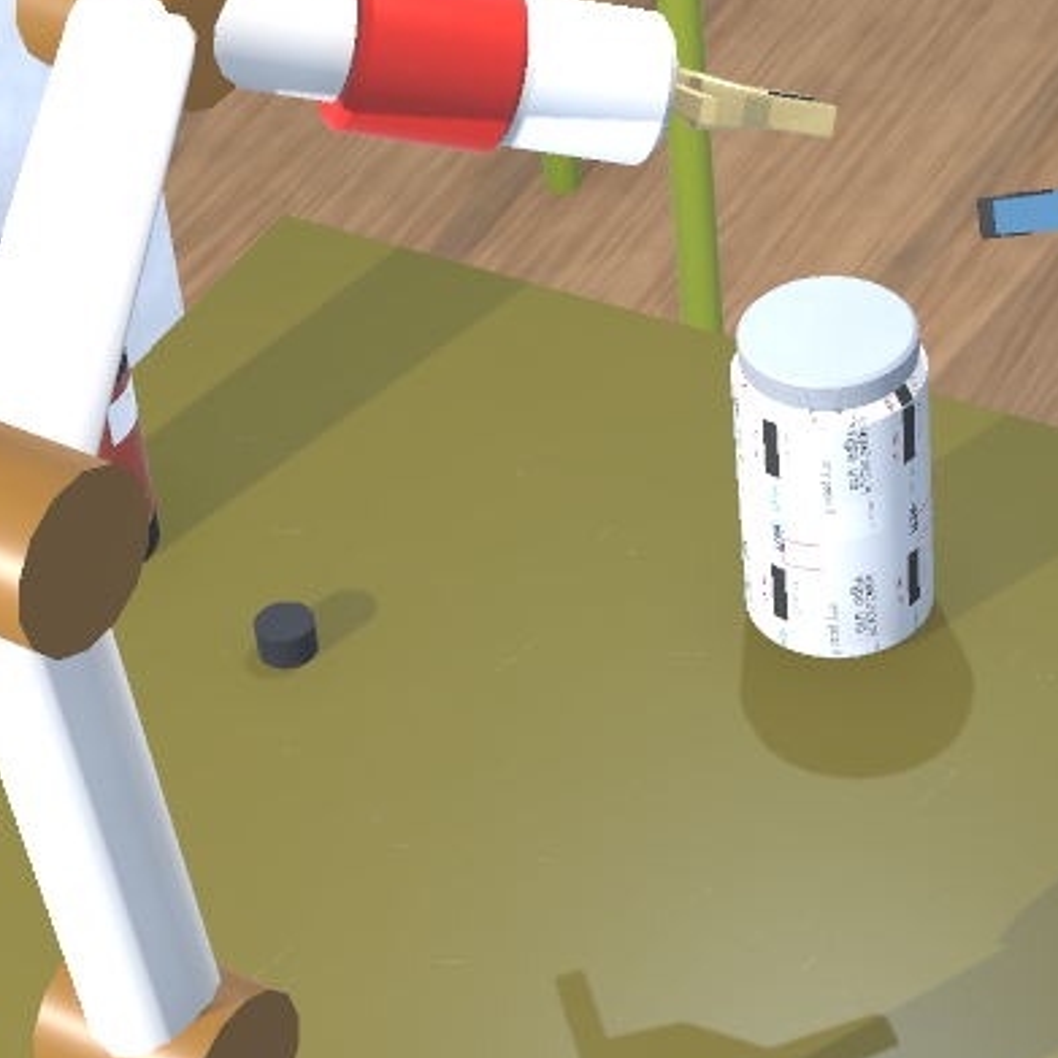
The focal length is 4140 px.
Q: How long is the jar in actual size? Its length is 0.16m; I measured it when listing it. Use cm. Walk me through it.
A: True size = 16.0 cm (from the question)
Answer: 16.0 cm
